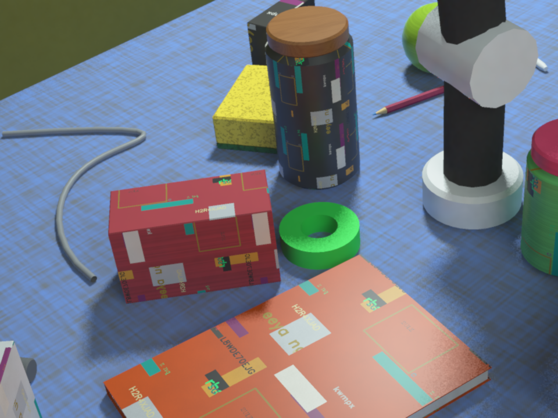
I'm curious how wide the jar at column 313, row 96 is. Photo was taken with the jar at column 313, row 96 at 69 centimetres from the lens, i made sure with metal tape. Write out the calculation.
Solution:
Distance = 69.0 cm (your figure)
Edges: (271, 100), (355, 95)
Size in pixels = √((355 - 271)² + (100 - 95)²) = 84 px
Focal length ≈ 970 px
Physical size = distance · size in pixels / focal length = 69.0 · 84 / 970 = 6.0 cm
